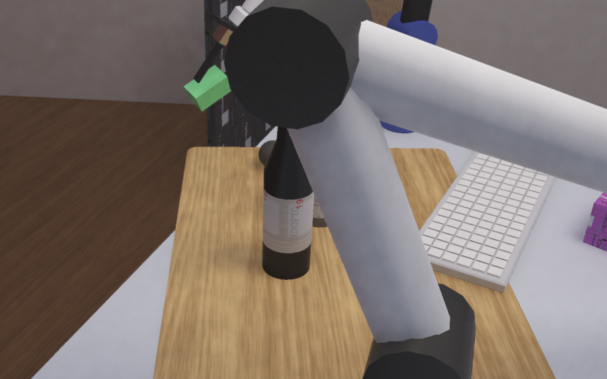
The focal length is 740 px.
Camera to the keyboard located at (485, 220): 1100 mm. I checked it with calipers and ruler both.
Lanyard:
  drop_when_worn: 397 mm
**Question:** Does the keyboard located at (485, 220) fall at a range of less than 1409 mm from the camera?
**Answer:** Yes

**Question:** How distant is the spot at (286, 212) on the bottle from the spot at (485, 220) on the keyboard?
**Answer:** Roughly 336 mm

